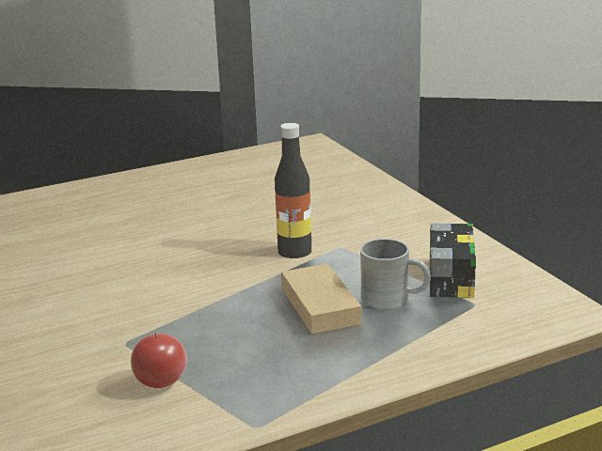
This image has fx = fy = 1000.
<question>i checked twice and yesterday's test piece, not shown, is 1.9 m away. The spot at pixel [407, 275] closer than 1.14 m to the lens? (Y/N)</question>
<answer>N.</answer>
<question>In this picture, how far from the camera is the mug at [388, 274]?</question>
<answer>That's 1.53 m.</answer>
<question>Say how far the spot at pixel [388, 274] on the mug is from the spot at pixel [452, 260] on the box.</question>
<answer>roughly 0.11 m</answer>
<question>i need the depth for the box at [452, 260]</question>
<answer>Roughly 1.56 m from the viewpoint.</answer>
